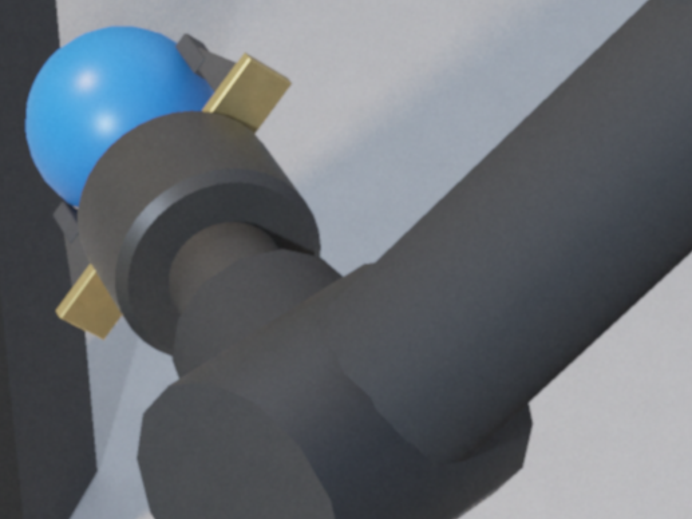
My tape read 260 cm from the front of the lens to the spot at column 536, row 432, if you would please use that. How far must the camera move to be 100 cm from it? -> 160 cm.
